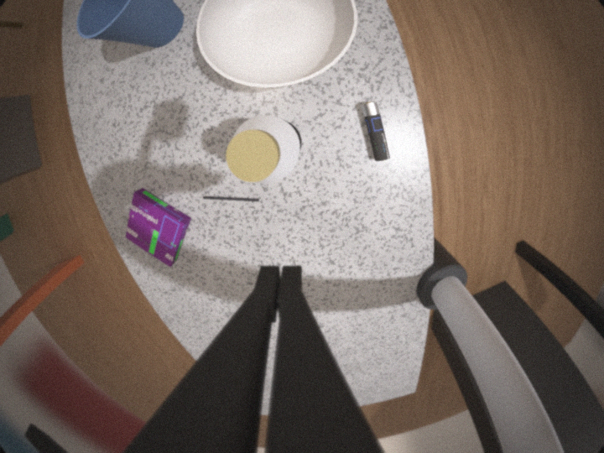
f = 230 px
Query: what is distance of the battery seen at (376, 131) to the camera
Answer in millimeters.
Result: About 223 millimeters.
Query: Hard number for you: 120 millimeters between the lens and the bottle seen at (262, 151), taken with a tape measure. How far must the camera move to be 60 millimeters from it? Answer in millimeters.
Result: 60 millimeters.
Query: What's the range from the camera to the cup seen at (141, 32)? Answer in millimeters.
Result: About 133 millimeters.
